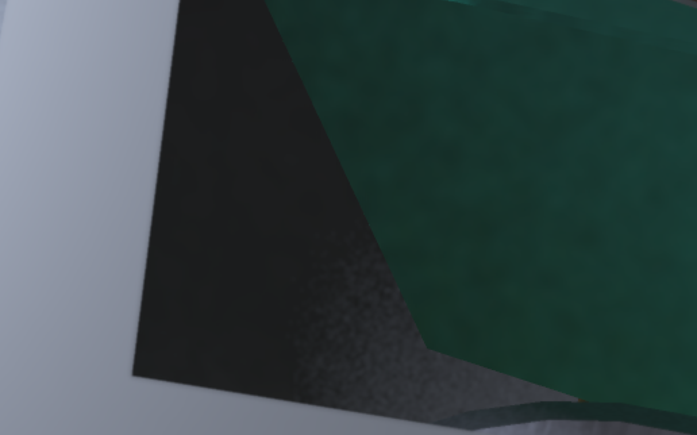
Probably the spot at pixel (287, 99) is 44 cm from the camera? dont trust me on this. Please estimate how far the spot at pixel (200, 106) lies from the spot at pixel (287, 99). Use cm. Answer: The 3D distance between the spot at pixel (200, 106) and the spot at pixel (287, 99) comes to 1.4 cm.
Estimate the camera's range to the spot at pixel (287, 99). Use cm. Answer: Relative to the camera, the spot at pixel (287, 99) sits at a depth of 51 cm.
